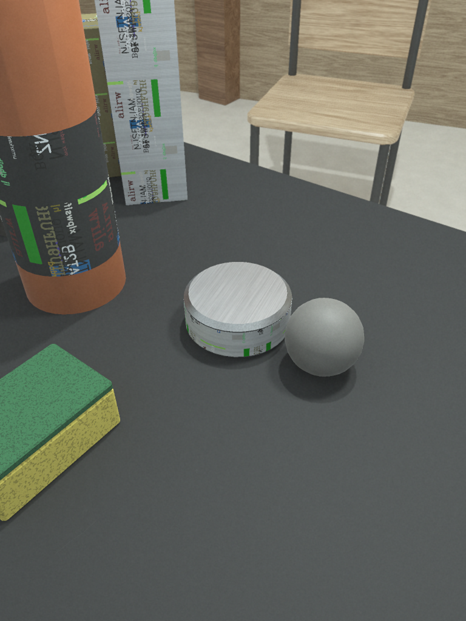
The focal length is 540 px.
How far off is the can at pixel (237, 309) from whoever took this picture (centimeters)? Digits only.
40.3
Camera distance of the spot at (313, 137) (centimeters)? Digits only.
255.5
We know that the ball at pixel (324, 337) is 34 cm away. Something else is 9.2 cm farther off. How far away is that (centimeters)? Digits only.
43.2
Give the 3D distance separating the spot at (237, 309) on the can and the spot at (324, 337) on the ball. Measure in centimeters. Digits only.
6.9
